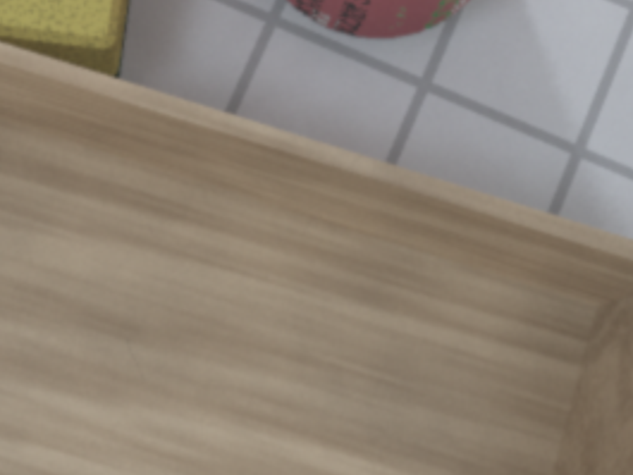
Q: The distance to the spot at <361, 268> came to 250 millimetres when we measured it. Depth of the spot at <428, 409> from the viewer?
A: 245 millimetres
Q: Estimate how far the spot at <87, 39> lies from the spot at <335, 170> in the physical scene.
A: 69 millimetres
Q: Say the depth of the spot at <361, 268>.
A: 250 millimetres
